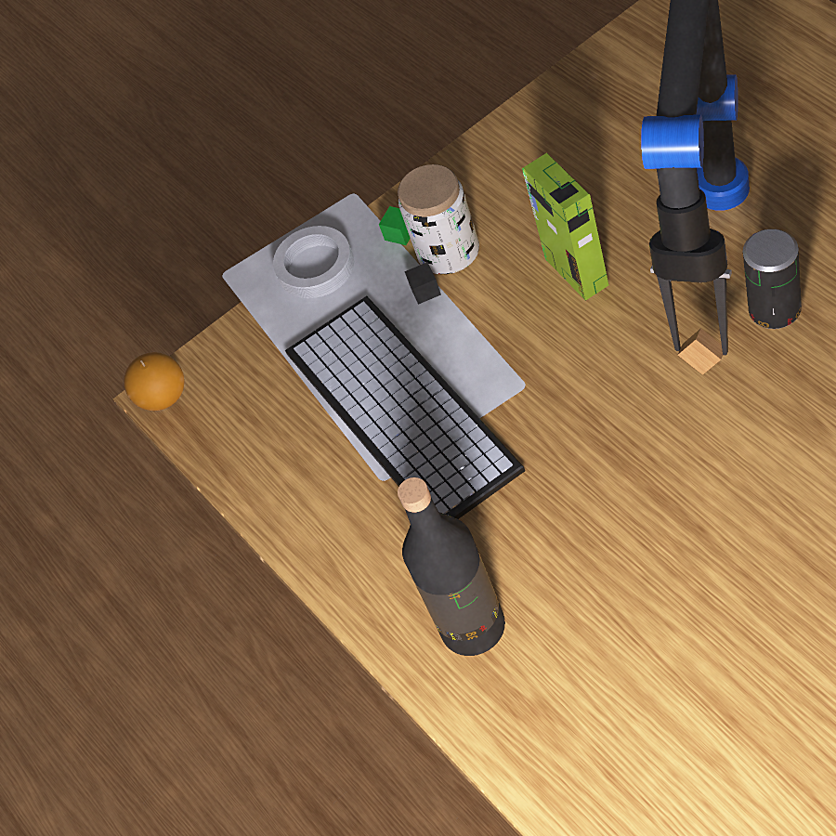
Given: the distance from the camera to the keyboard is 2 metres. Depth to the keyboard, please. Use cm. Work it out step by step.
Distance ≈ 200.0 cm (given)
No estimate is needed, so the answer is 200.0 cm.
